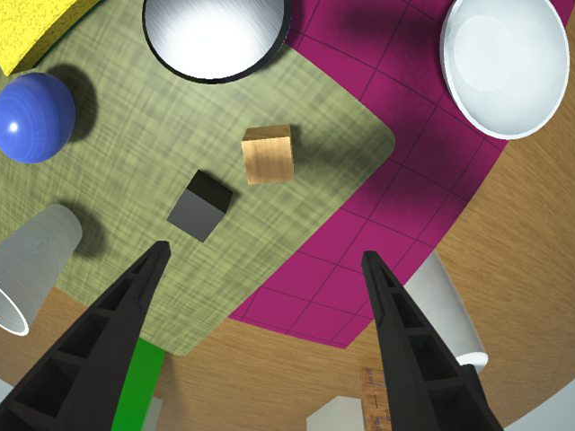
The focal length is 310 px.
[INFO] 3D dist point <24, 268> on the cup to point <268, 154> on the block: 198 millimeters
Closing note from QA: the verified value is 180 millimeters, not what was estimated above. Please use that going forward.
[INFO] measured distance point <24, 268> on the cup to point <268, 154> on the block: 180 millimeters
